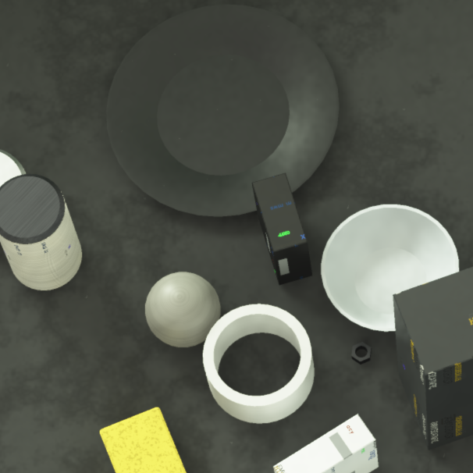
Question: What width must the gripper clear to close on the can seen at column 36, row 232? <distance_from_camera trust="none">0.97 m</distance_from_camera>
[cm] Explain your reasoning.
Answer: Depth ≈ 238.8 cm
Edge pixels: (2, 246), (70, 218)
Size in pixels = √((70 − 2)² + (246 − 218)²) = 74 px
Focal length ≈ 2740 px
Physical size = depth × size in pixels ÷ focal length = 238.8 × 74 ÷ 2740 = 6.4 cm
